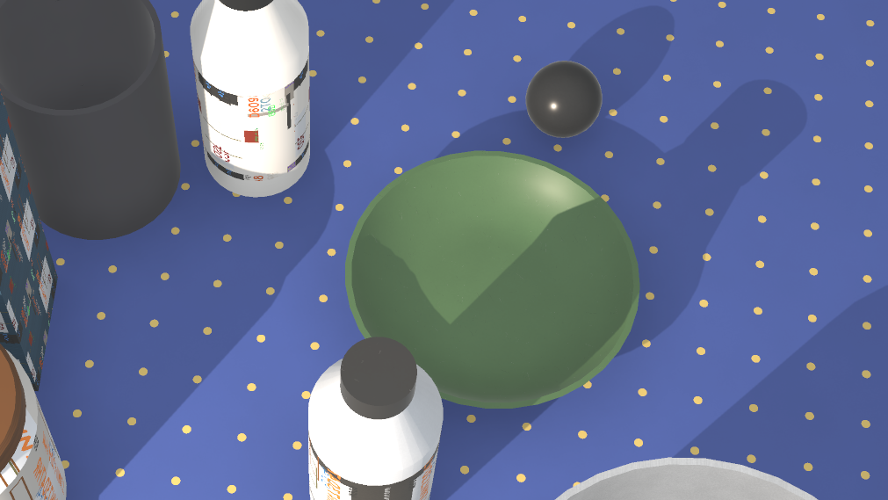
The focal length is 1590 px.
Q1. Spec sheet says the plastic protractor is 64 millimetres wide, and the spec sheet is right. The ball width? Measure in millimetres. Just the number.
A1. 37

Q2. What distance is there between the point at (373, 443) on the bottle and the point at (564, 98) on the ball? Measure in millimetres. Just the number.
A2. 244

